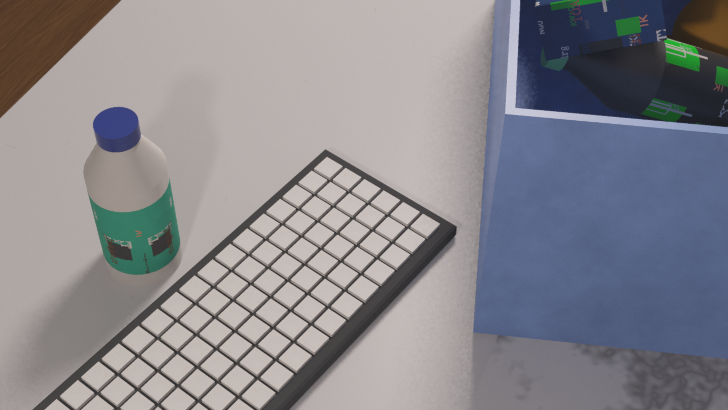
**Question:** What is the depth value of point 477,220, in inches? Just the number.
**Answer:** 35.4

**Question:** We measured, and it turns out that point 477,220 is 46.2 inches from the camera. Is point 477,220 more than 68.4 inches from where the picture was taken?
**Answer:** No

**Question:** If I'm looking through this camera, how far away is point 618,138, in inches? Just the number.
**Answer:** 34.2

